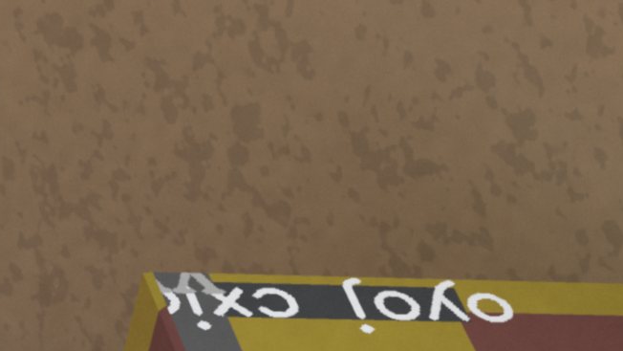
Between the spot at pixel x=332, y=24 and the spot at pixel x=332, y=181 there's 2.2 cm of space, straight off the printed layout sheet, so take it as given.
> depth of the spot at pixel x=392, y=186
53.2 cm.
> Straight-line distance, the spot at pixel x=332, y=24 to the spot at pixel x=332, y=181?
2.2 cm.
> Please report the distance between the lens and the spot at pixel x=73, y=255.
57.7 cm.
